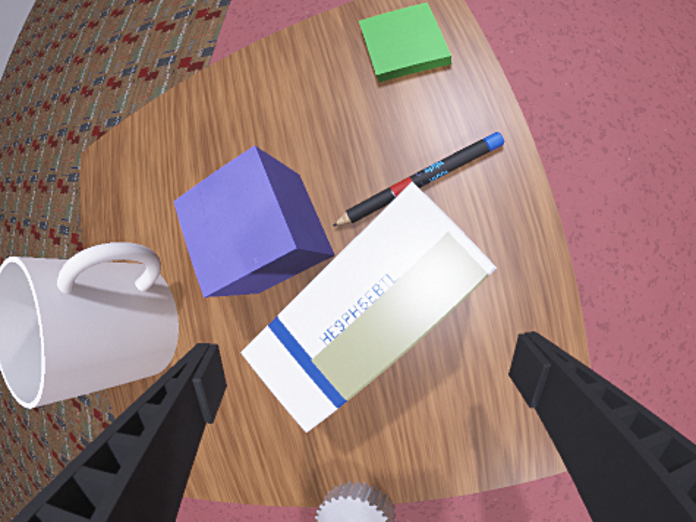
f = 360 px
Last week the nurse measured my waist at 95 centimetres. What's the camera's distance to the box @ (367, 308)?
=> 11 centimetres.
